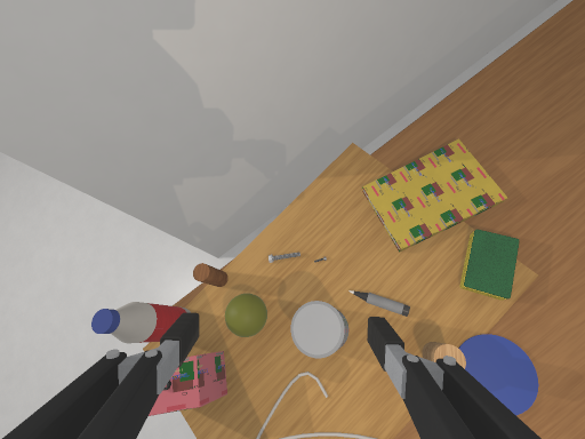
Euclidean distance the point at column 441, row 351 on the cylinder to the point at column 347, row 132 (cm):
86.2
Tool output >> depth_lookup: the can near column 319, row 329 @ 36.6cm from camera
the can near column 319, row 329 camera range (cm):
36.6
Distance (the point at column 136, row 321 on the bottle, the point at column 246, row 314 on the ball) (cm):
14.7
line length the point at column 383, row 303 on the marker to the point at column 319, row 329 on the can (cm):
14
